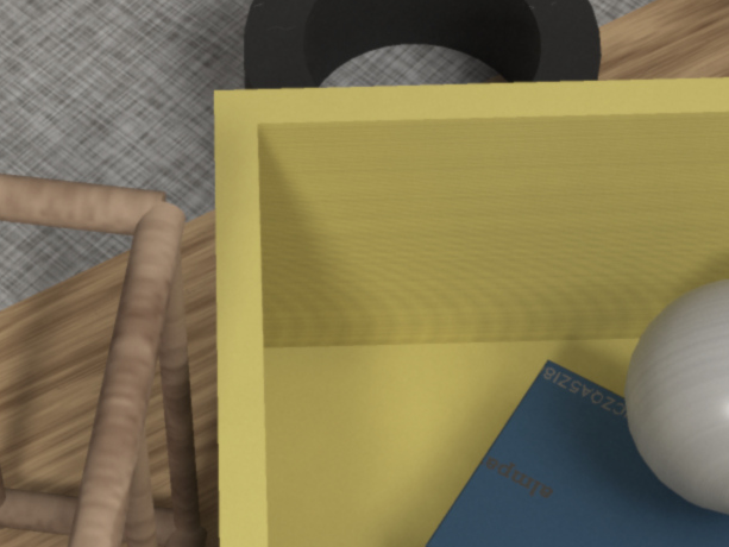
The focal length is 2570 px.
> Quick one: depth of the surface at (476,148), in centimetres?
72.5 cm
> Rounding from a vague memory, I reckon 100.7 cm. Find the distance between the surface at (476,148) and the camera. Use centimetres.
72.5 cm
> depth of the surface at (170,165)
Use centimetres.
85 cm
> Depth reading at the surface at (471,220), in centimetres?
75.4 cm
